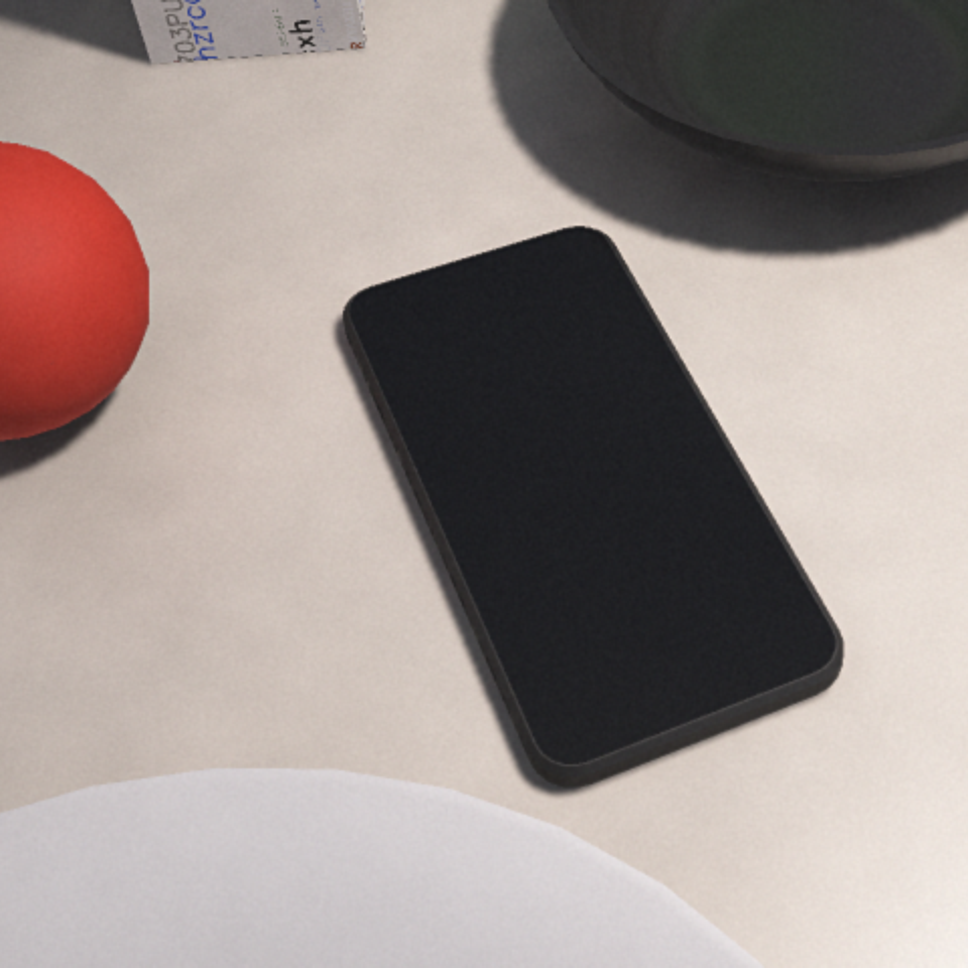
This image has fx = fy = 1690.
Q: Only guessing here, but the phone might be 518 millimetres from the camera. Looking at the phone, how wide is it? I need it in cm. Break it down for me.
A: Distance ≈ 38.9 cm
Edges: (442, 555), (724, 434)
Apparent size = √((724 - 442)² + (555 - 434)²) = 307 px
Actual size = distance · apparent size / focal length = 38.9 · 307 / 1690 = 7.1 cm
